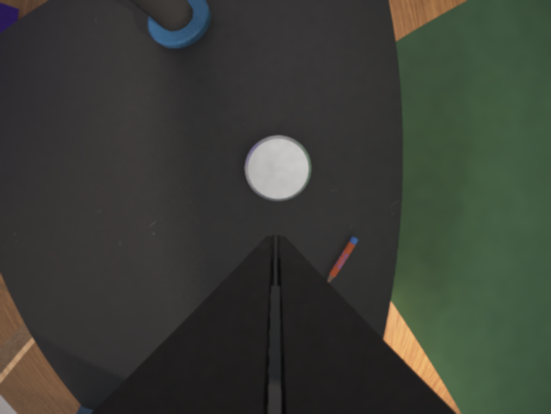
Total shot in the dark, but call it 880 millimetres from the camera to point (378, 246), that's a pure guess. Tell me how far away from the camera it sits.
About 409 millimetres
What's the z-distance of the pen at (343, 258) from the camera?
About 400 millimetres
